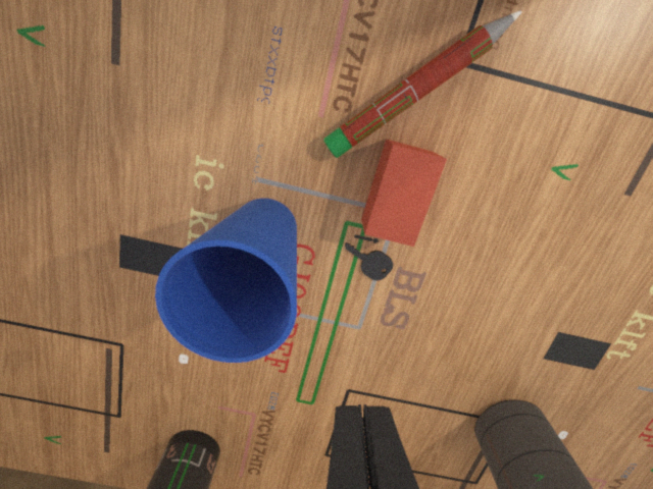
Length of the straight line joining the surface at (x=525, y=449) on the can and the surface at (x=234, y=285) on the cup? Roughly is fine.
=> about 10 inches
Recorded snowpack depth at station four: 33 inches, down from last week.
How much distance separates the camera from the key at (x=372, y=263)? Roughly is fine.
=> about 12 inches
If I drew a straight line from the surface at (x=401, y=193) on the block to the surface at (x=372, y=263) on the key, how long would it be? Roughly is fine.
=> about 3 inches
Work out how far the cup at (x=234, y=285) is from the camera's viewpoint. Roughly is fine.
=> about 10 inches
